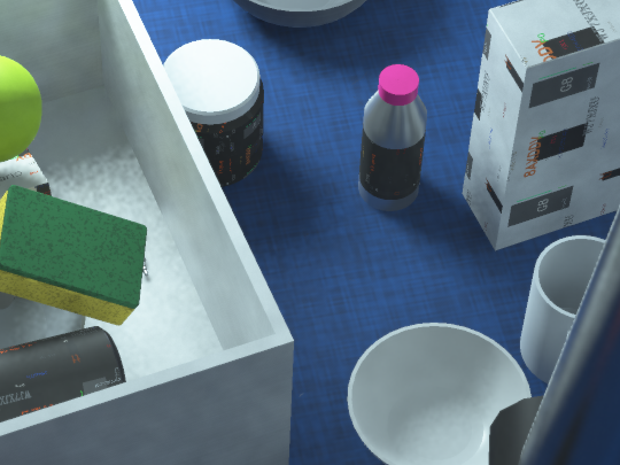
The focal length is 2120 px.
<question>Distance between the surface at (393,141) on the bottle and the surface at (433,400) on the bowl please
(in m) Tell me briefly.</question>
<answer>That's roughly 0.2 metres.</answer>
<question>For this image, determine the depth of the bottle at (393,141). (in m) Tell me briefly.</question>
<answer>Looks like 1.62 metres.</answer>
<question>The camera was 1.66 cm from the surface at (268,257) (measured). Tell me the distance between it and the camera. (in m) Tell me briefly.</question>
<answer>I think there's been a mix-up: it looks like 1.66 metres, not 1.66 cm.</answer>
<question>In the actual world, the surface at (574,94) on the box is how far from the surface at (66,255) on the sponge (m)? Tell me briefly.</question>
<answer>My estimate is 0.39 metres.</answer>
